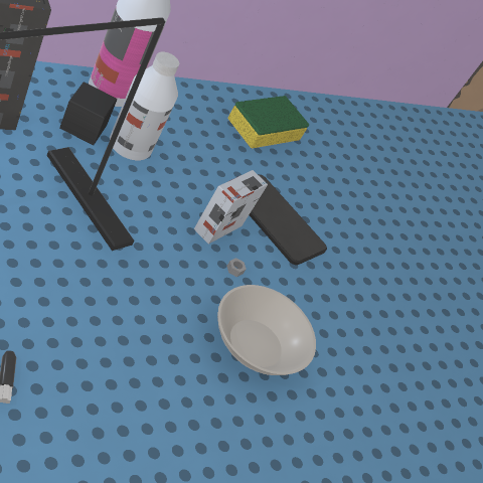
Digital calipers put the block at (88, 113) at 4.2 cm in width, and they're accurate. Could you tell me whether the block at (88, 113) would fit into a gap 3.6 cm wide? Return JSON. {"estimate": false}
